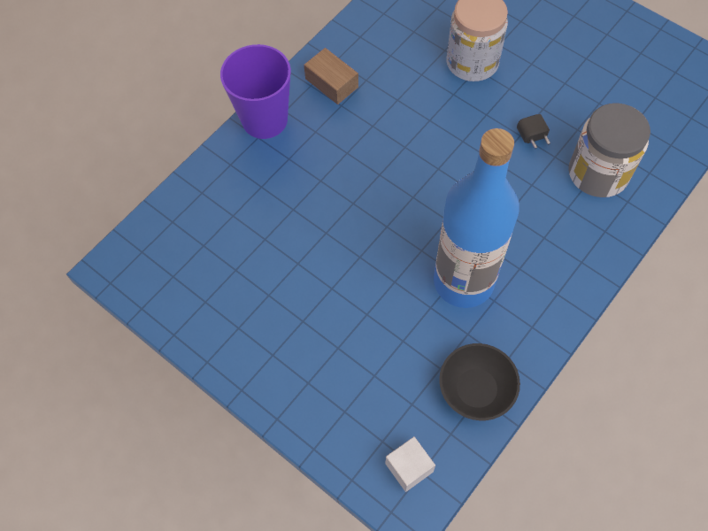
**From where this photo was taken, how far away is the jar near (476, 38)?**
~107.2 cm.

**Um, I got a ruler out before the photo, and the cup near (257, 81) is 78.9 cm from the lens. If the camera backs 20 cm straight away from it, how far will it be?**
98.9 cm.

